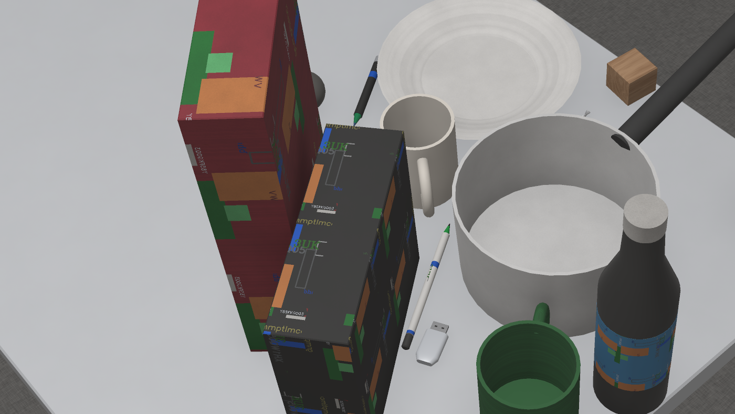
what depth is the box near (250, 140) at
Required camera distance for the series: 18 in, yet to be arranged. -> 37.9 in
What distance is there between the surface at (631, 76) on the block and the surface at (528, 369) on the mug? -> 12.7 in
